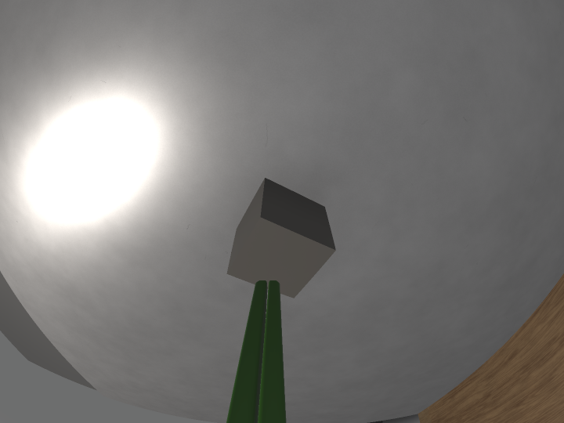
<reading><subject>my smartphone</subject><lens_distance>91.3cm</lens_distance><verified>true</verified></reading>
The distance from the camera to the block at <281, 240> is 15.2cm.
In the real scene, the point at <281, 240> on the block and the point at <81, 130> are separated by 16.8cm, point to point.
